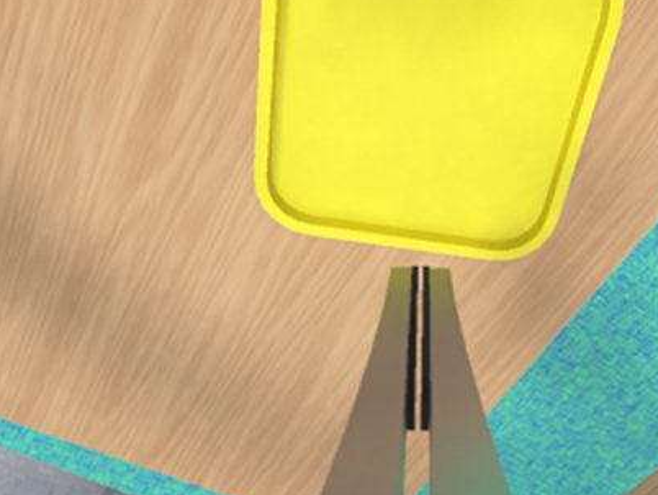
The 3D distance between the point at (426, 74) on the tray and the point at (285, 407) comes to 285 millimeters.
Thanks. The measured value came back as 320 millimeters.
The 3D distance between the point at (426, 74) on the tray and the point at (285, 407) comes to 320 millimeters.
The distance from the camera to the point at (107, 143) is 381 millimeters.
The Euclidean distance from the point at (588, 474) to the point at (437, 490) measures 510 millimeters.
